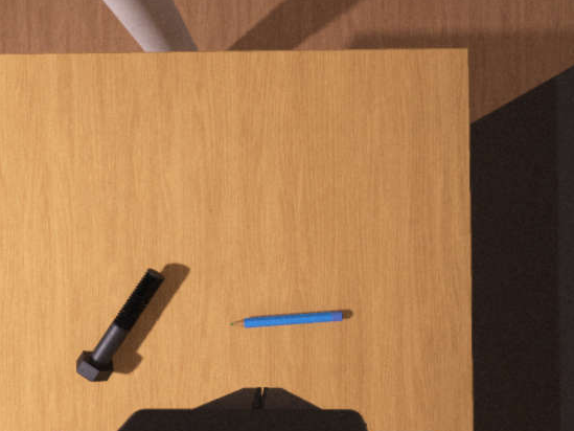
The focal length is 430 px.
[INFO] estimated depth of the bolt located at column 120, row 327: 16 inches
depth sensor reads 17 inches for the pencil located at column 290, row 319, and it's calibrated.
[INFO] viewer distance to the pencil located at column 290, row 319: 17 inches
